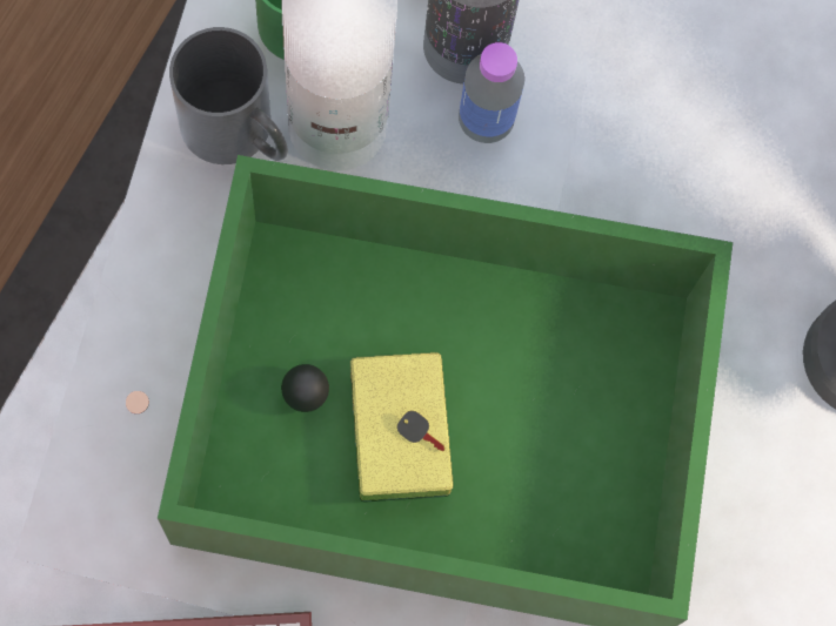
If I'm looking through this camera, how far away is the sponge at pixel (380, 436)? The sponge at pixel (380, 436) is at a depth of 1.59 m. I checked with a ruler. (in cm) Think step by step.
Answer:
Depth = 159.0 cm (from the question)
So the depth is 159.0 cm.
